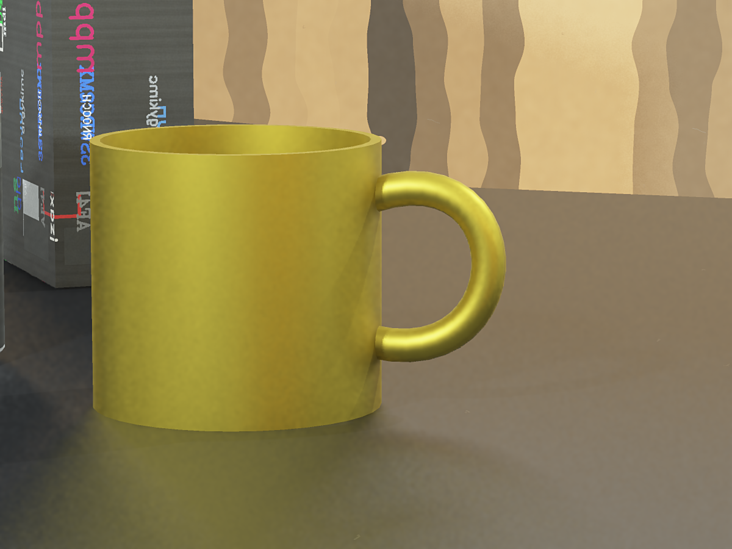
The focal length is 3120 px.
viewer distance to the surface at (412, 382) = 945 mm.
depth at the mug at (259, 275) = 865 mm.
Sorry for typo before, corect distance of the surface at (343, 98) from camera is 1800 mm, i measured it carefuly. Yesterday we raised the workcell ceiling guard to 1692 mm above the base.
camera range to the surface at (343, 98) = 1800 mm.
